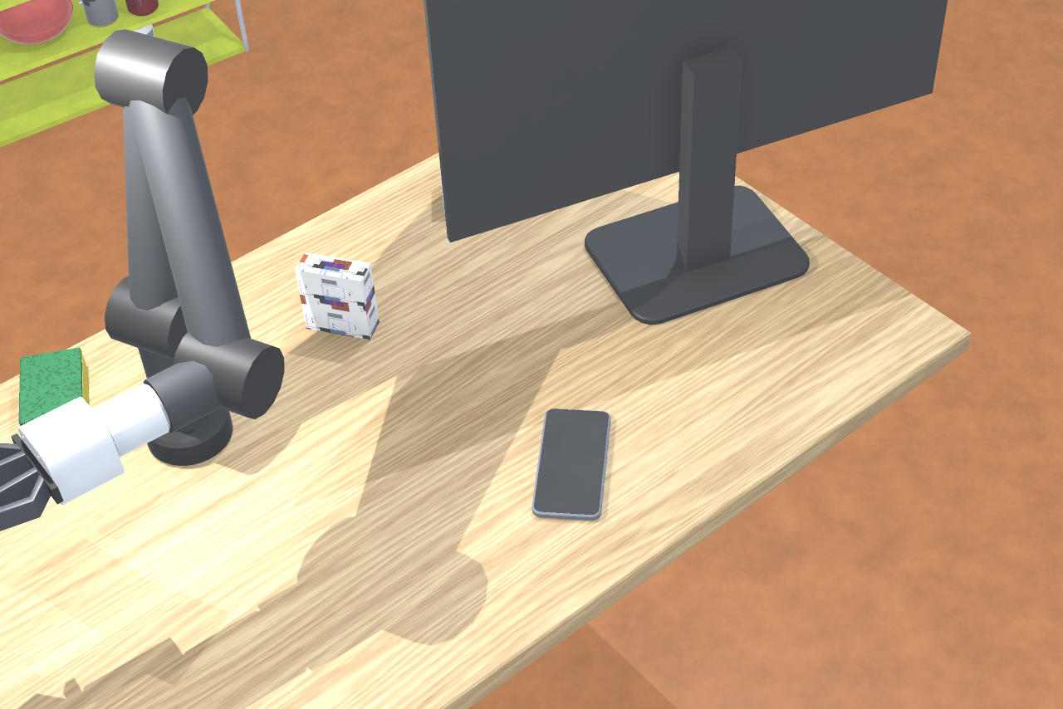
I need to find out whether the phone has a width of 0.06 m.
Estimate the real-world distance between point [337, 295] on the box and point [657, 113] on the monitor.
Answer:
0.39 m
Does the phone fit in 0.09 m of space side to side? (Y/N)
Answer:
Y
